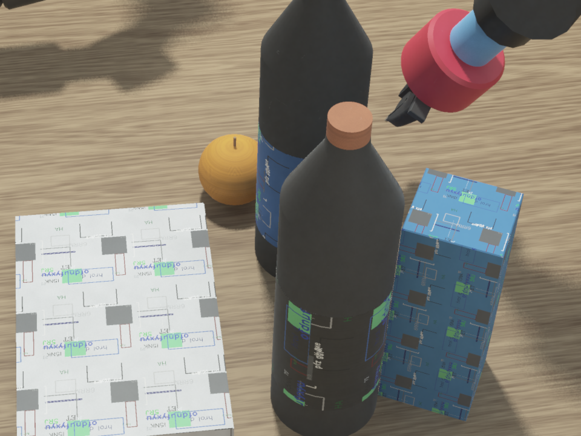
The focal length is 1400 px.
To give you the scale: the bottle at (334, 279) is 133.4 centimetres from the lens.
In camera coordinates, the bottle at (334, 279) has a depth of 133.4 centimetres.
